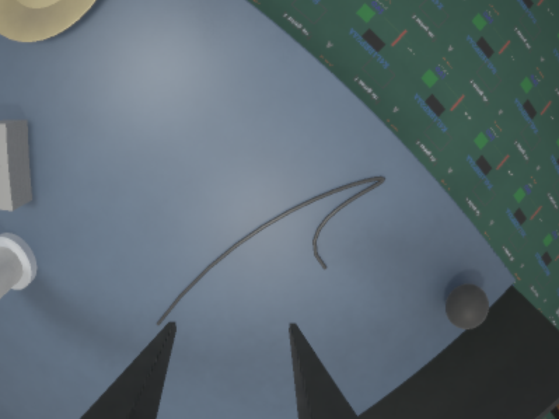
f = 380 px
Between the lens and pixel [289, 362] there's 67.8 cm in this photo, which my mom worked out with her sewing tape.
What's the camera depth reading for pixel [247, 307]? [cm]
63.5 cm from the camera.
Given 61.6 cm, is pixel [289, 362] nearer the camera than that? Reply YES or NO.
NO
